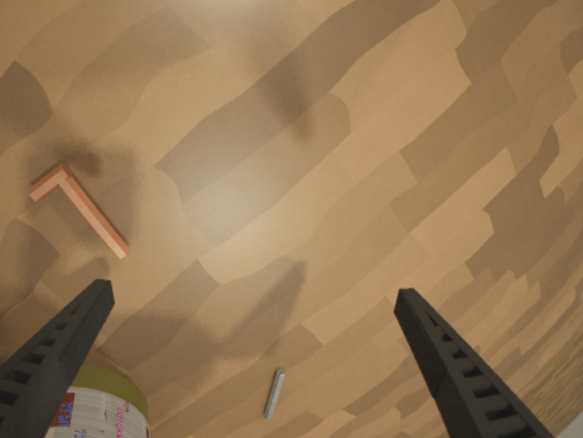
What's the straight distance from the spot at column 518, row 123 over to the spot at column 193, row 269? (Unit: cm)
18.1
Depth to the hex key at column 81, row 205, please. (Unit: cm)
12.7
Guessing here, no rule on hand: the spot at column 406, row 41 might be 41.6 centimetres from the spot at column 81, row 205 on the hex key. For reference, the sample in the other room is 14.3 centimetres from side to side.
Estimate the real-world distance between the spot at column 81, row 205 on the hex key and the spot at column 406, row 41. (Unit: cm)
14.4
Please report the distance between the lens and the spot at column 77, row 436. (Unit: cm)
12.6
